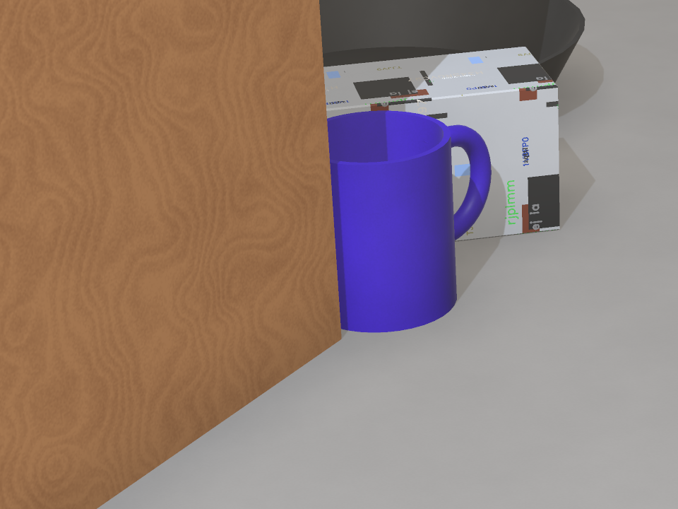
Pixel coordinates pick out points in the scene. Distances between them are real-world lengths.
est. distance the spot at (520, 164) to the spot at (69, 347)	11.7 in
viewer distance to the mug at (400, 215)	31.2 in
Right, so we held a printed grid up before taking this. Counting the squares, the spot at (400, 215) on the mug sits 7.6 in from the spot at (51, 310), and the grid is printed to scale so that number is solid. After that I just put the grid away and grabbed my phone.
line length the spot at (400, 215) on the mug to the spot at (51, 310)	7.6 in
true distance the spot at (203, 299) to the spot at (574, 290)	7.8 in
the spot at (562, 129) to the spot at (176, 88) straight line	15.5 in
